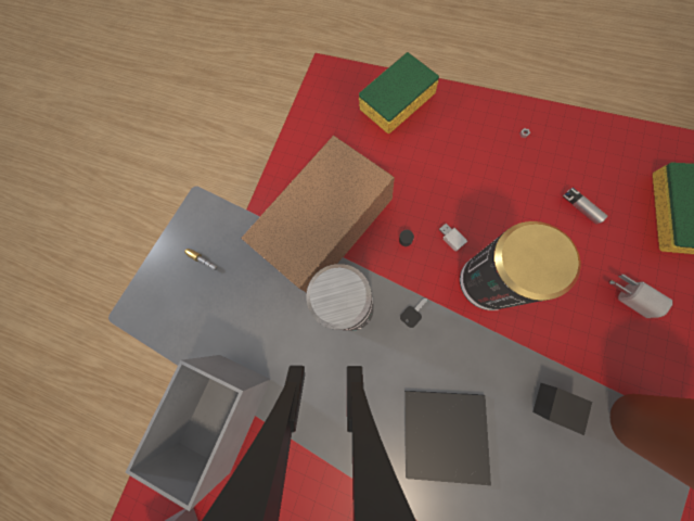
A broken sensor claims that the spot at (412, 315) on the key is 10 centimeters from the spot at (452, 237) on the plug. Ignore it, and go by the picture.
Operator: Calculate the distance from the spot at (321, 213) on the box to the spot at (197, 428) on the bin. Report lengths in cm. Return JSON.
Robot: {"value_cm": 28.7}
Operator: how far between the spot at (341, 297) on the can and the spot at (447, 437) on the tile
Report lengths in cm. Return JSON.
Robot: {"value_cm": 21.2}
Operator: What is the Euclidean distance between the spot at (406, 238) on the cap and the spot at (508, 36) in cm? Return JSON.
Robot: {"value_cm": 151}
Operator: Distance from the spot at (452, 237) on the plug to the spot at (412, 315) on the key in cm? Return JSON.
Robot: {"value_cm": 10.6}
